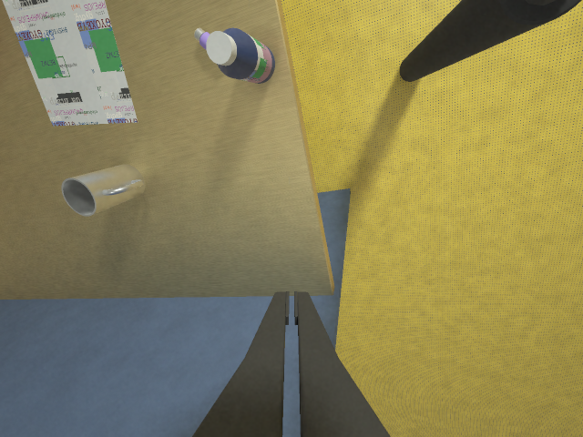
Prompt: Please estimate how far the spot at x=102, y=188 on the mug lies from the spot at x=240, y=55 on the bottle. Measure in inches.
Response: 13

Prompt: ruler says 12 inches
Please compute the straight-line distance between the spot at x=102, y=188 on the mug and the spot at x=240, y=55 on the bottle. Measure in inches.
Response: 12

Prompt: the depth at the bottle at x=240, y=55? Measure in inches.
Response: 10.3

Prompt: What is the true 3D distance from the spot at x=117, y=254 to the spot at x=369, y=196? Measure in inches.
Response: 35.4

